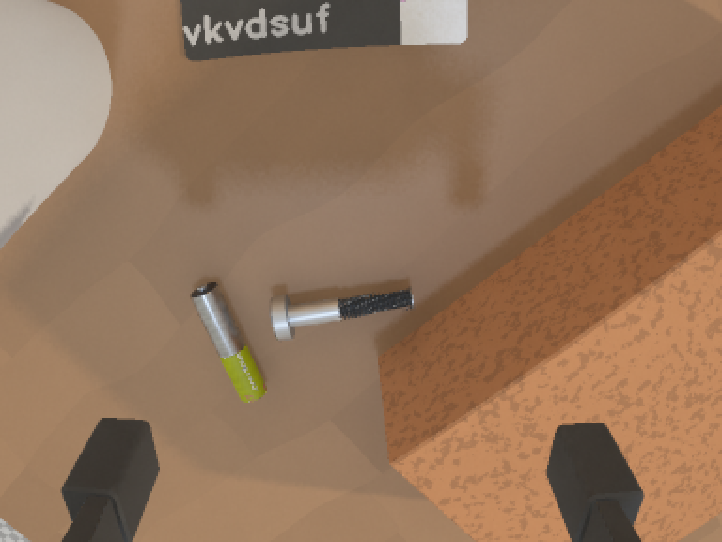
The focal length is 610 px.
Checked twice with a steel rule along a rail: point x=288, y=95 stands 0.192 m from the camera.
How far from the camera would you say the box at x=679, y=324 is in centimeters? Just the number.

15.5

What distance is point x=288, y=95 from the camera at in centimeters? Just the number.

19.2

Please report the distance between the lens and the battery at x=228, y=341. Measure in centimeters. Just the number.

21.3

